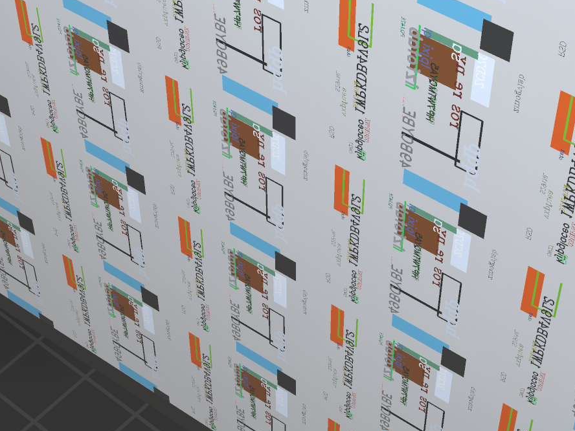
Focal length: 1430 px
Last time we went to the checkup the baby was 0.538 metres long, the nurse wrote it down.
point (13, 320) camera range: 0.671 metres.
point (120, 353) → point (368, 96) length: 0.193 metres.
